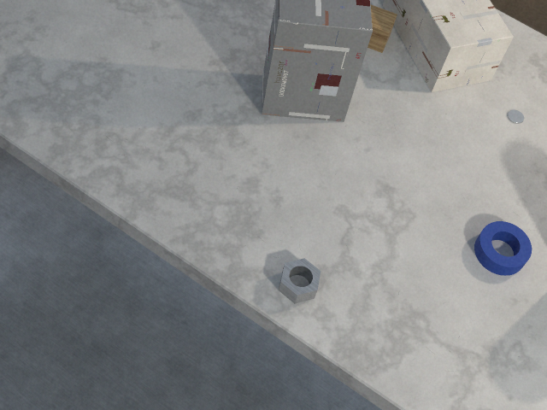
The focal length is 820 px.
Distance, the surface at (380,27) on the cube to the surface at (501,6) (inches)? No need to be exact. 52 in
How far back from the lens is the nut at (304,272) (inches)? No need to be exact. 34 in
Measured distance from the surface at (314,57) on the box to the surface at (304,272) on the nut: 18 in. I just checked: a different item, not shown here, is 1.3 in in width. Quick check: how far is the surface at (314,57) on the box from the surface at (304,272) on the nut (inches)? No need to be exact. 18 in
